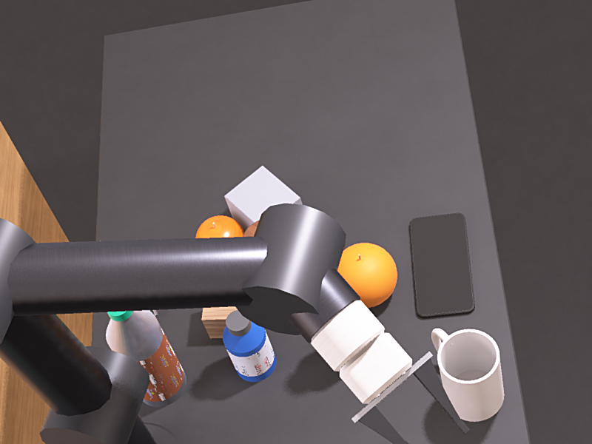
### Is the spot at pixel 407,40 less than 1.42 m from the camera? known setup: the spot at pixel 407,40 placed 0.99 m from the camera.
yes

